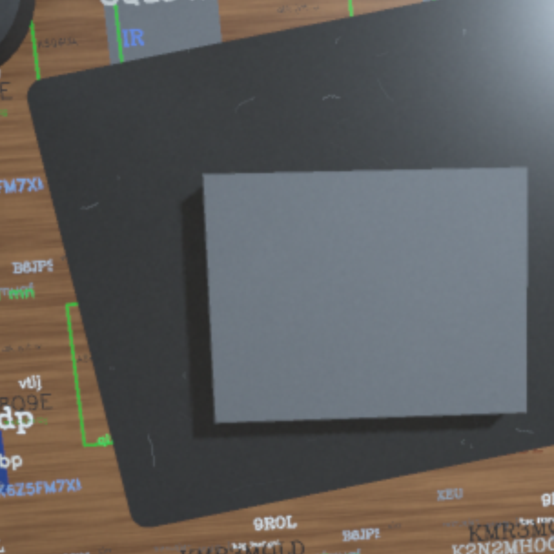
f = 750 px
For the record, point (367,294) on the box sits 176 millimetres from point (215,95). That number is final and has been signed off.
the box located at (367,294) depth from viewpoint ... 507 millimetres
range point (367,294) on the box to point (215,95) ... 176 millimetres
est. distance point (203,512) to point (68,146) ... 281 millimetres
